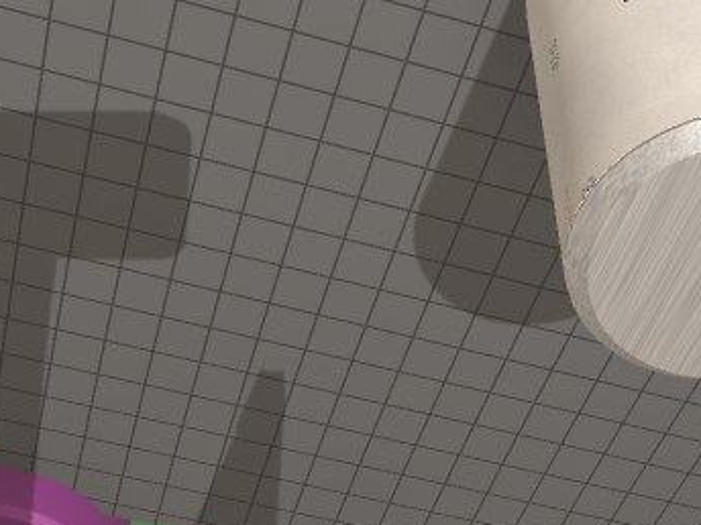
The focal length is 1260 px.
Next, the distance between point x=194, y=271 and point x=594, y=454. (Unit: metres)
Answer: ~0.159 meters
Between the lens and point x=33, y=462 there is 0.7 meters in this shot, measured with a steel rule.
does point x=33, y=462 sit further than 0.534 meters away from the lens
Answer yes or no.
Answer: Yes
